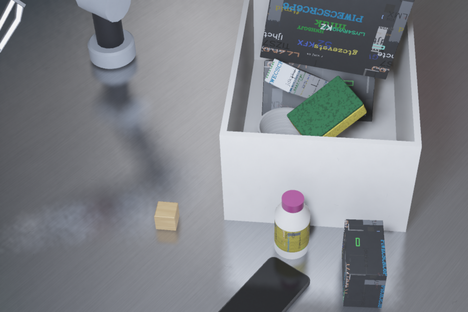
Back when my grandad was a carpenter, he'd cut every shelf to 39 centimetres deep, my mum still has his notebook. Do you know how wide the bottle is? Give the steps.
Distance: about 108.6 cm
Endpoints: (274, 224), (309, 224)
Size in pixels = 309 - 274 = 35 px
Focal length: about 810 px
True size = distance * size in pixels / focal length = 108.6 * 35 / 810 = 4.7 cm
